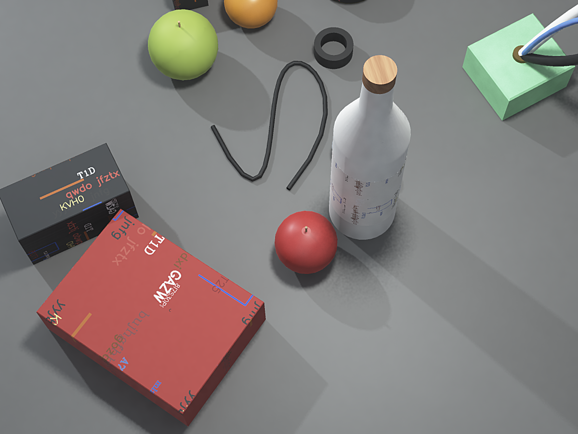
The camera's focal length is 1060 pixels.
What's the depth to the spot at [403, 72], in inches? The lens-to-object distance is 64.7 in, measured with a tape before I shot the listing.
64.7 in
